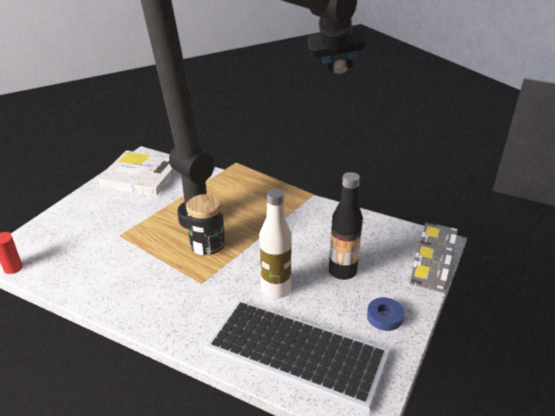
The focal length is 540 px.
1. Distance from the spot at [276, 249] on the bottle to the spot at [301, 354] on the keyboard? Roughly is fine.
My estimate is 19 centimeters.
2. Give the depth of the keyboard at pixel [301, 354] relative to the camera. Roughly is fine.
The keyboard at pixel [301, 354] sits about 93 centimeters away.
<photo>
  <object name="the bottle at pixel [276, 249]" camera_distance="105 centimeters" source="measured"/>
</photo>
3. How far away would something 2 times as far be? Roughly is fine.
That comes to 210 centimeters.
